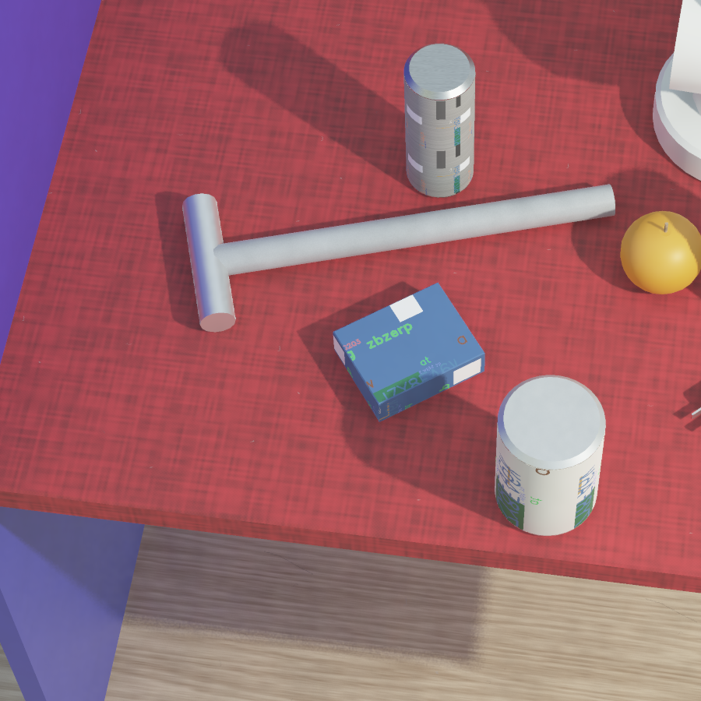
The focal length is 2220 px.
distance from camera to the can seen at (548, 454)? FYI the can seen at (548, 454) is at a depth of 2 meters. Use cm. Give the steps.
Distance = 200.0 cm (as stated)
Answer: 200.0 cm
